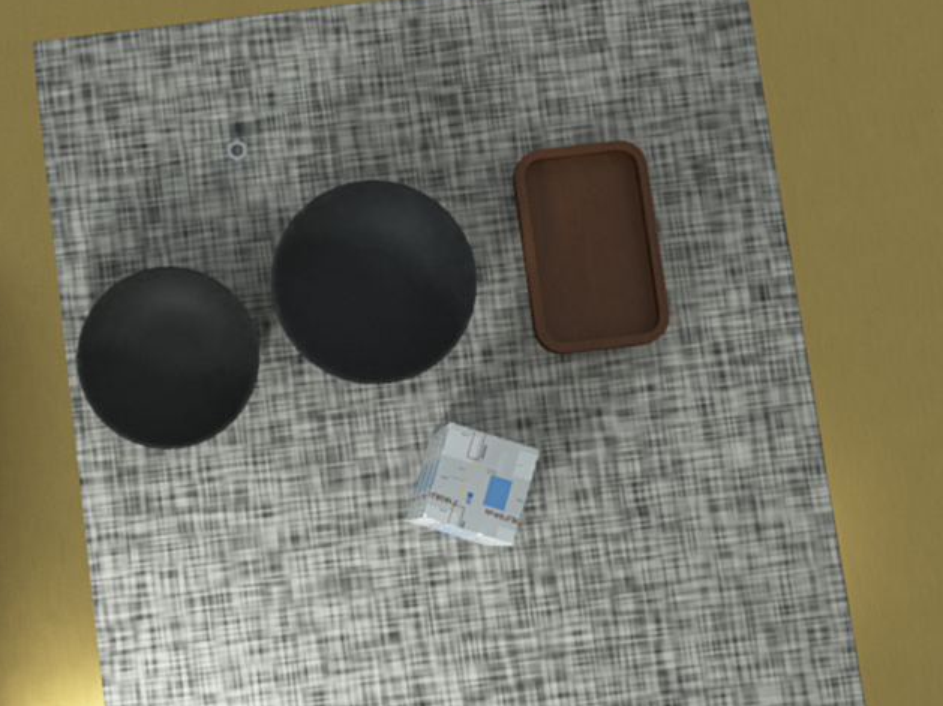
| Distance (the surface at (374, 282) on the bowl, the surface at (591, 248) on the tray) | 0.6 feet |
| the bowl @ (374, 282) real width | 0.5 feet |
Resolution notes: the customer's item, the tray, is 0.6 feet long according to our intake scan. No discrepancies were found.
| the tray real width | 0.4 feet |
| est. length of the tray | 0.6 feet |
